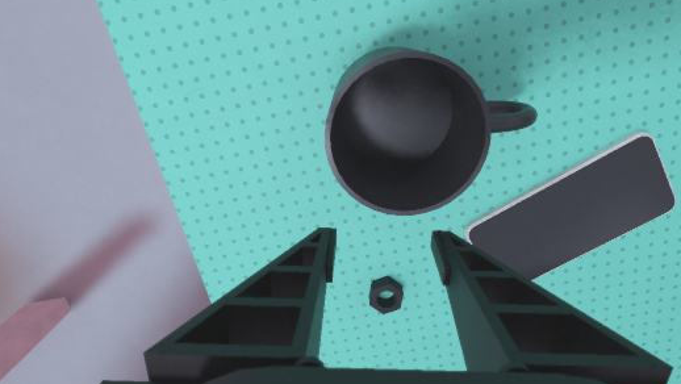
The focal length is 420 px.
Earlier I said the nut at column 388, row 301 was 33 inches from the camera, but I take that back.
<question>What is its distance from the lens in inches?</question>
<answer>14 inches</answer>
